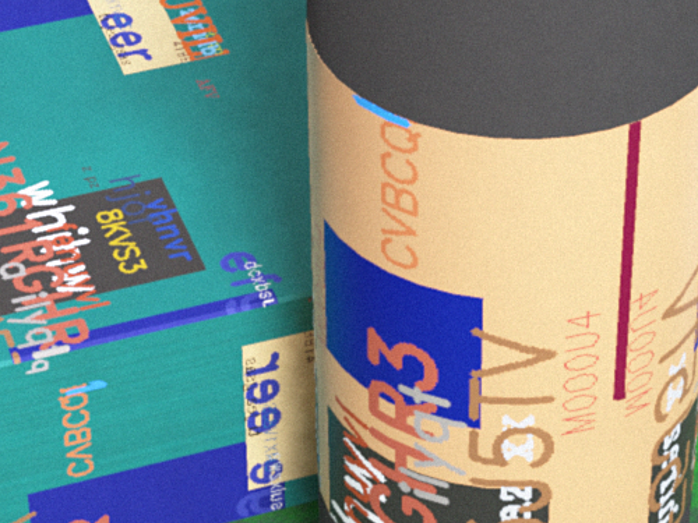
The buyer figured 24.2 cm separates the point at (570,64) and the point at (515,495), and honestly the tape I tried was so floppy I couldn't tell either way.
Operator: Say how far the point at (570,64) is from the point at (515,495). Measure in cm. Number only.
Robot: 9.8
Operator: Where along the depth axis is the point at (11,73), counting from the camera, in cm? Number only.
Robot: 65.6
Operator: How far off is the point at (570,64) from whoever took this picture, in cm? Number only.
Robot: 47.4
